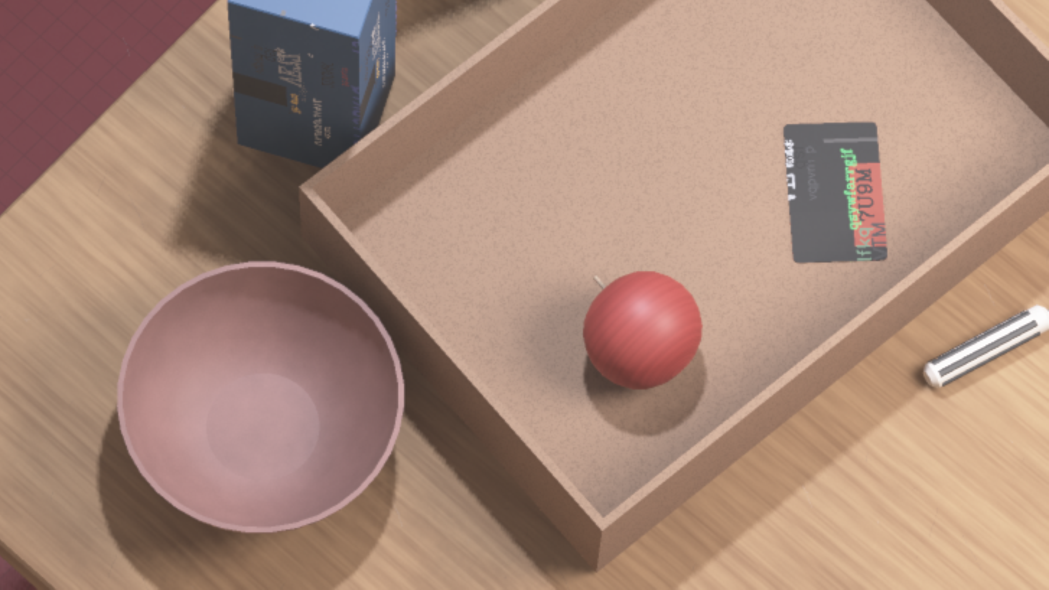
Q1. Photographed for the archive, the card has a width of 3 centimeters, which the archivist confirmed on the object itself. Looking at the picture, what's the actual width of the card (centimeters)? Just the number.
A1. 3

